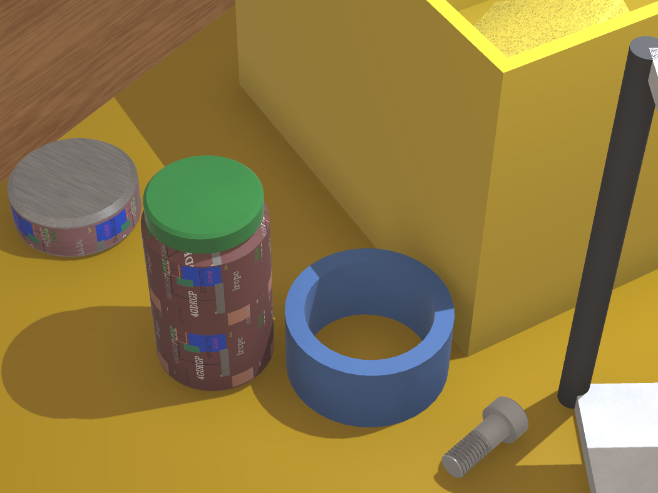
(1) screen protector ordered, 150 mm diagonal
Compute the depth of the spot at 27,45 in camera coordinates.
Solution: 2367 mm.
